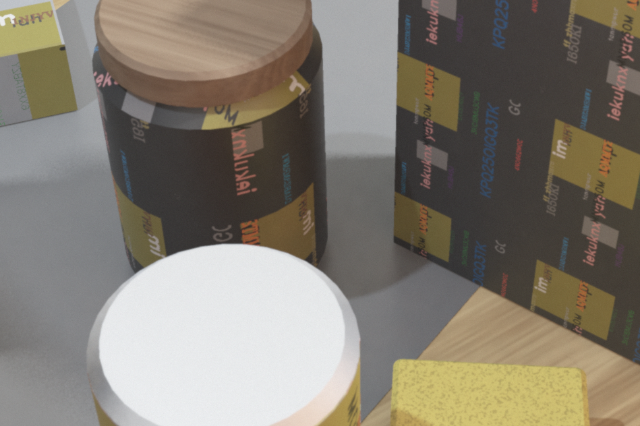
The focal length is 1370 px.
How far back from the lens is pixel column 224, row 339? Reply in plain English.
Along the camera's viewing axis, pixel column 224, row 339 is 37 cm out.
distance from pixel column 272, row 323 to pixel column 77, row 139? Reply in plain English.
The direct distance between pixel column 272, row 323 and pixel column 77, row 139 works out to 24 cm.
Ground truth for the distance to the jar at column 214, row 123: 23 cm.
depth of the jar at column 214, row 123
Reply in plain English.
Seen from the camera, the jar at column 214, row 123 lies at a depth of 23 cm.
